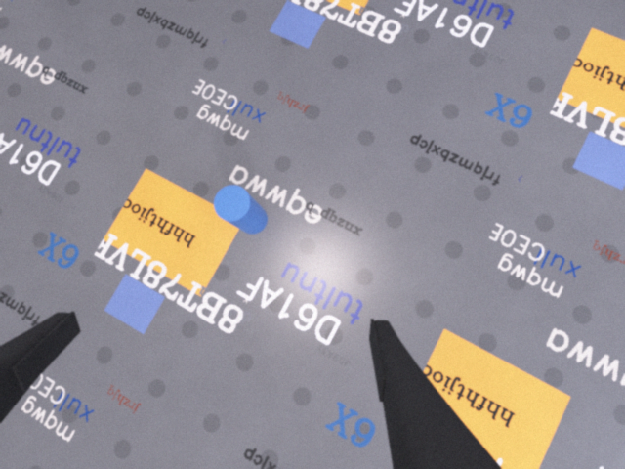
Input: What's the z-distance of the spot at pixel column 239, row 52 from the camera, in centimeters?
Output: 28.4 cm
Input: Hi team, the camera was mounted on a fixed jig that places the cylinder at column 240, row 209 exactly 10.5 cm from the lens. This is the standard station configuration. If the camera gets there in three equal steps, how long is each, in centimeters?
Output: 3.5 cm
